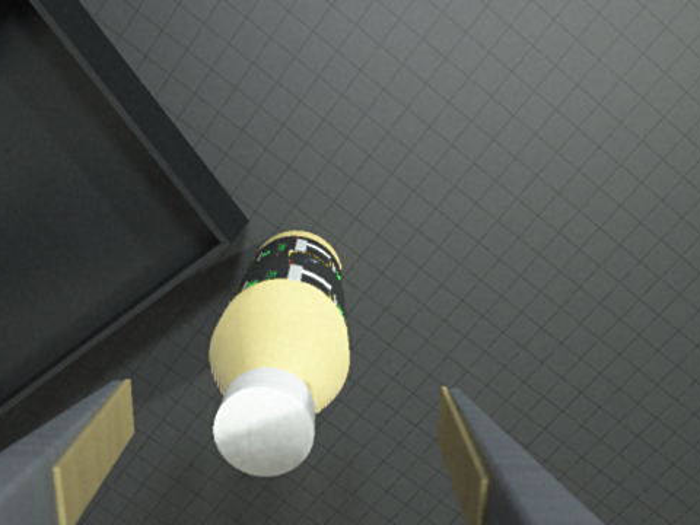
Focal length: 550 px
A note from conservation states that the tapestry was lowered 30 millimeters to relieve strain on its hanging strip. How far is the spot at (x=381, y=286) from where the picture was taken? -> Roughly 333 millimeters
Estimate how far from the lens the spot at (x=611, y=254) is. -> Roughly 333 millimeters
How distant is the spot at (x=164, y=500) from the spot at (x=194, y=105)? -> Roughly 262 millimeters
